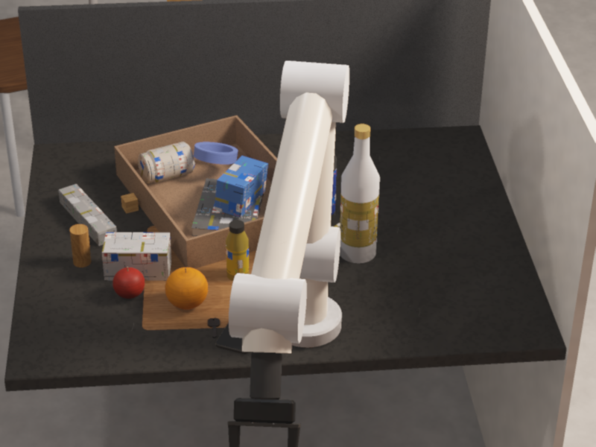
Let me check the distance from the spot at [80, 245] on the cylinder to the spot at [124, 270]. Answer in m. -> 0.13
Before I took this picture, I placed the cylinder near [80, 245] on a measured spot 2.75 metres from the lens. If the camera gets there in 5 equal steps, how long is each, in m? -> 0.55
